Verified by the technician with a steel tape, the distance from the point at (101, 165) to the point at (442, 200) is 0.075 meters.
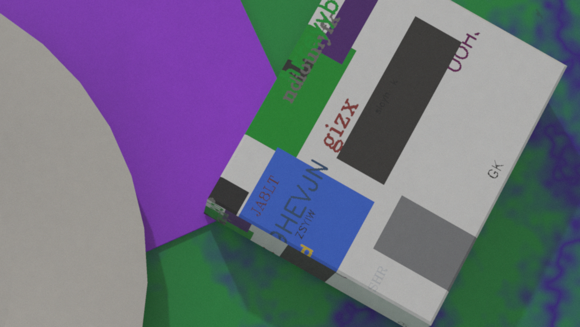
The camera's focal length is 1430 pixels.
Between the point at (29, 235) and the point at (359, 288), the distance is 0.074 meters.
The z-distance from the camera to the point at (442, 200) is 0.31 meters.
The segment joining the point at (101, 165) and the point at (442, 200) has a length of 0.075 meters.
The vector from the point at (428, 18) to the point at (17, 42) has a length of 0.091 meters.
